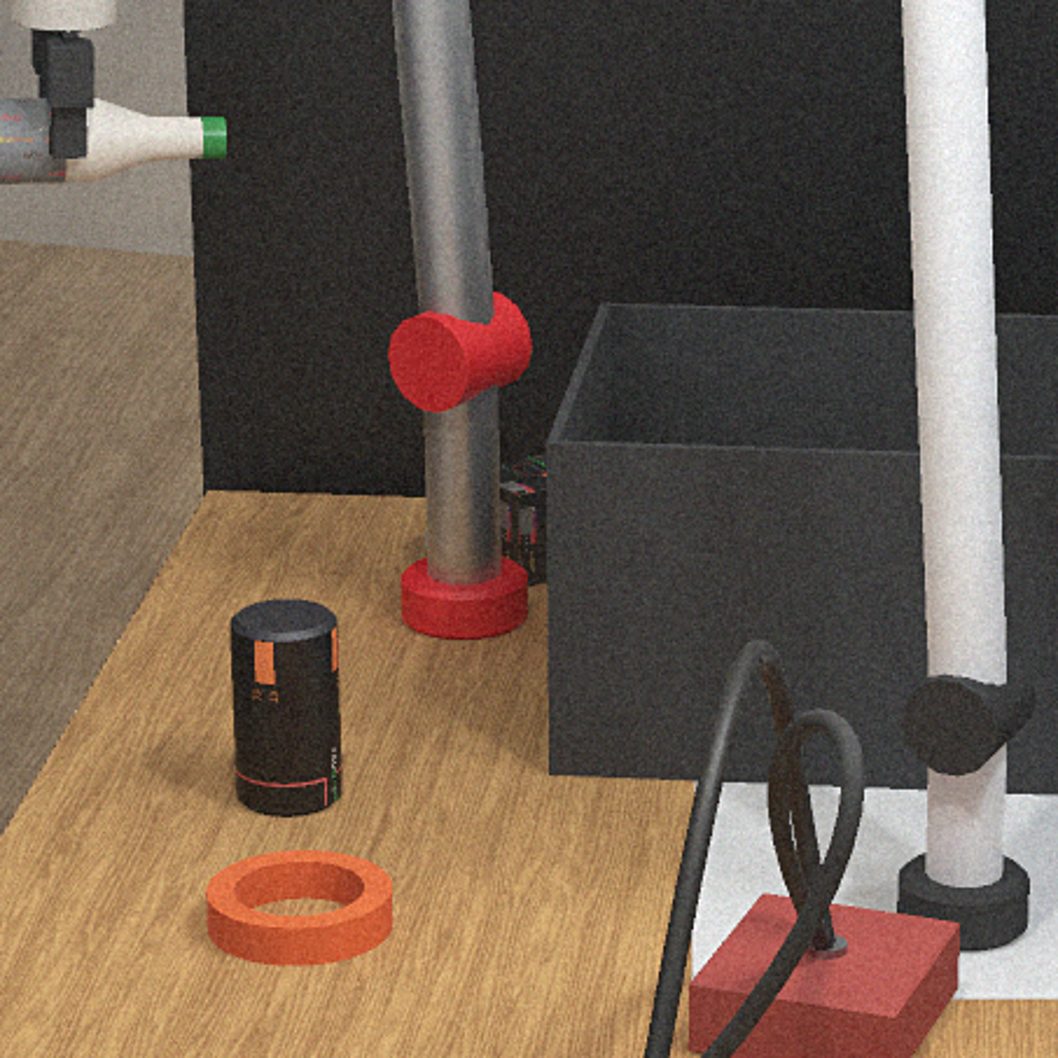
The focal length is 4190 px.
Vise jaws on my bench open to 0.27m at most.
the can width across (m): 0.06
